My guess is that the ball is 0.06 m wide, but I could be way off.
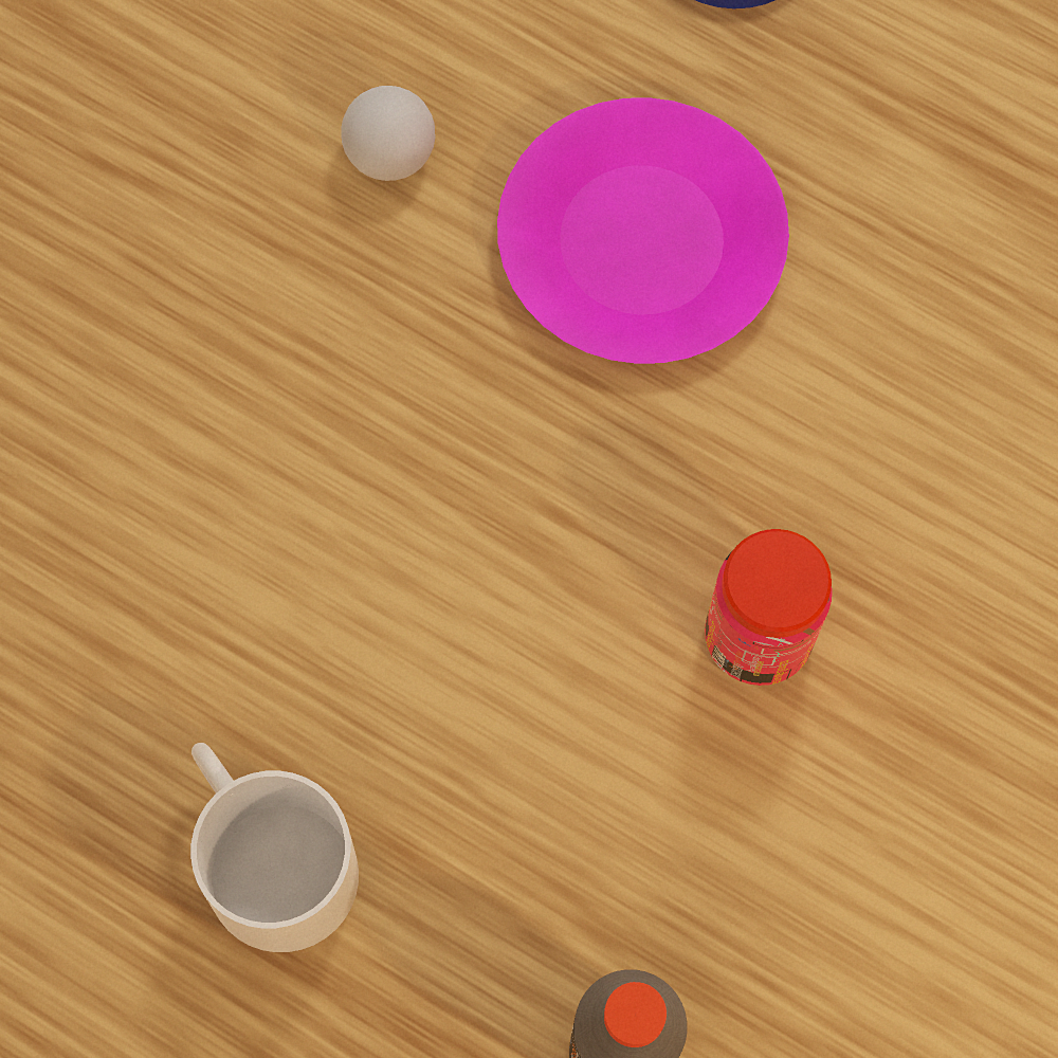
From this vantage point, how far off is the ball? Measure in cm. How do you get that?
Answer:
True size ≈ 5.5 cm
Endpoints: (341, 133), (434, 133)
Apparent size = 434 − 341 = 93 px
Focal length ≈ 2540 px
Distance from the camera = focal length × true size ÷ apparent size = 2540 × 5.5 ÷ 93 = 150.2 cm
